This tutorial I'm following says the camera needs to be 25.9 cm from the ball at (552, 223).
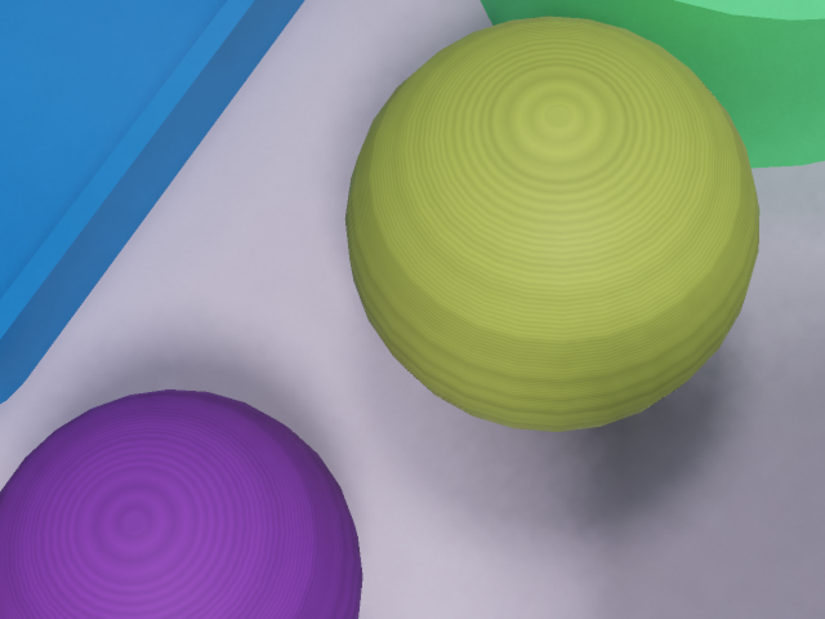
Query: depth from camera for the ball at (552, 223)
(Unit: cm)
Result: I'd estimate 22.9 cm.
